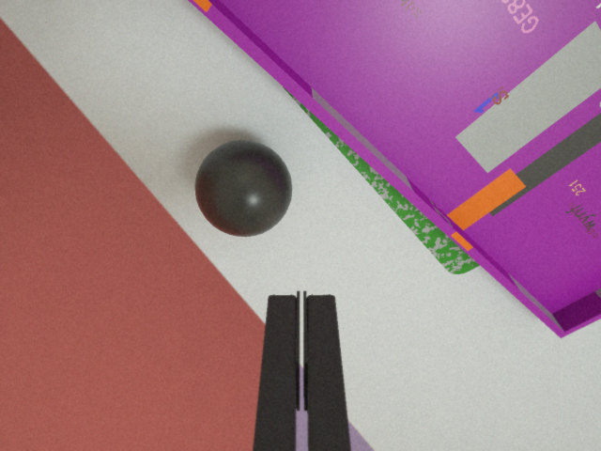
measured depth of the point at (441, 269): 9 inches.
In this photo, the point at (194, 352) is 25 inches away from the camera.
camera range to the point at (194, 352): 25 inches.
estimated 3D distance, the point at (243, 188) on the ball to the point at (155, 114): 2 inches.
